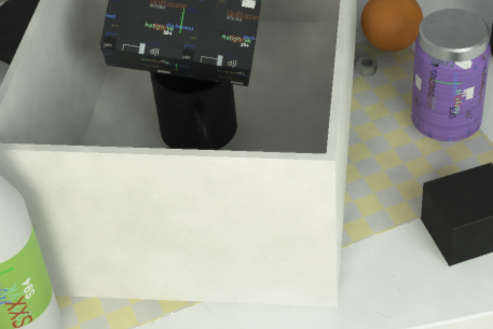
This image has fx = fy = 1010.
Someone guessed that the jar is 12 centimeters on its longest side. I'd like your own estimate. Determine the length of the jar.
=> 12.6 centimeters.
